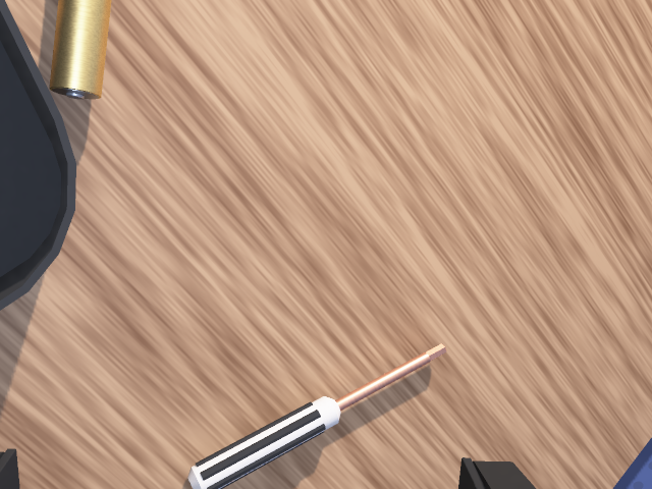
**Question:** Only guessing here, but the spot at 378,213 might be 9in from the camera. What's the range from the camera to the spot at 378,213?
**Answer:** Roughly 11.5in

